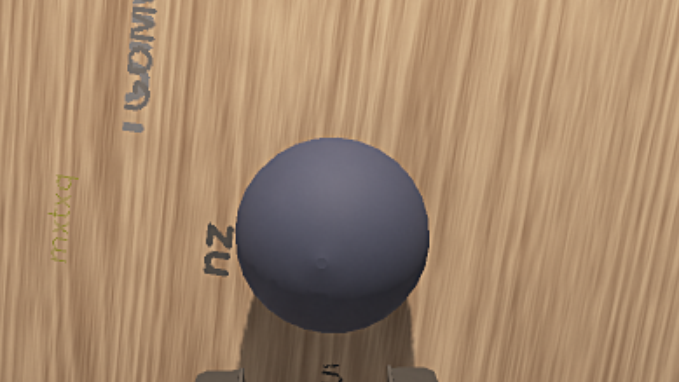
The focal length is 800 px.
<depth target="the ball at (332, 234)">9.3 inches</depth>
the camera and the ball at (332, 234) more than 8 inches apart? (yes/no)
Yes.
